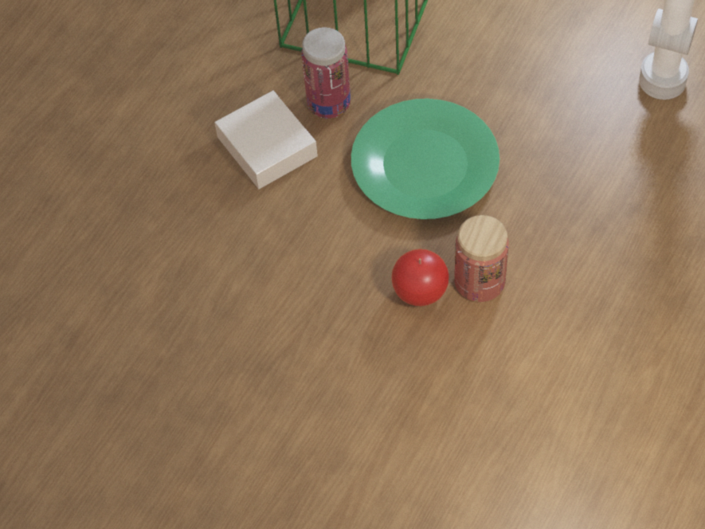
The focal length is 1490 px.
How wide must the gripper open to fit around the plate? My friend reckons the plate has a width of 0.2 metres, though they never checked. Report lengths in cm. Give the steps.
Depth ≈ 209.4 cm
Endpoints: (351, 158), (499, 158)
Size in pixels = 499 − 351 = 148 px
Real size = depth × size in pixels ÷ focal length = 209.4 × 148 ÷ 1490 = 20.8 cm
